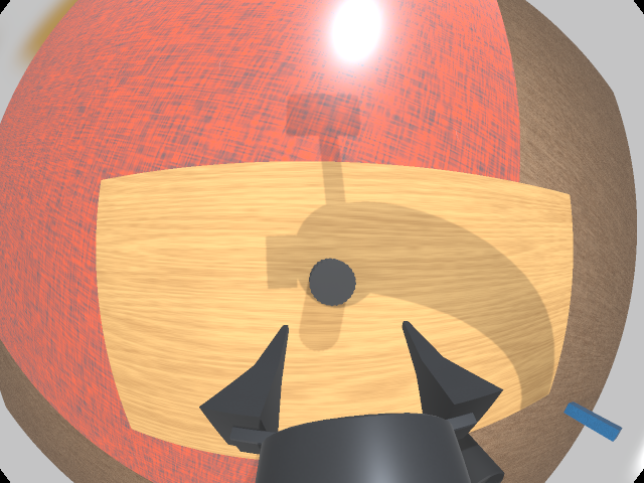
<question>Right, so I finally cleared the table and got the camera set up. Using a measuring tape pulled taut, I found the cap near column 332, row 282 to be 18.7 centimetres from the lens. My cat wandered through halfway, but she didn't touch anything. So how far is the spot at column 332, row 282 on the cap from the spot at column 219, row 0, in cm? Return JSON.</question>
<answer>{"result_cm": 43.2}</answer>
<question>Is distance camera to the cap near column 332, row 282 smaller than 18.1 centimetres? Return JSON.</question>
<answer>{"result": false}</answer>
